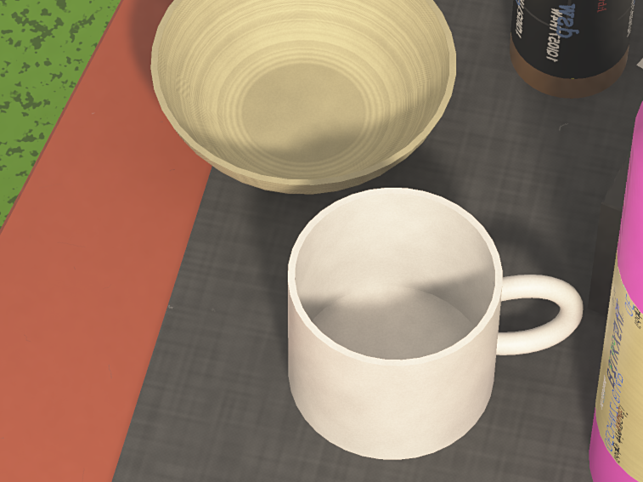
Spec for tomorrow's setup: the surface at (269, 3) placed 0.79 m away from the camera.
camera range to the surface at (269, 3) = 1.54 m
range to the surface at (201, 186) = 1.51 m
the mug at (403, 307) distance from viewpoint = 1.46 m
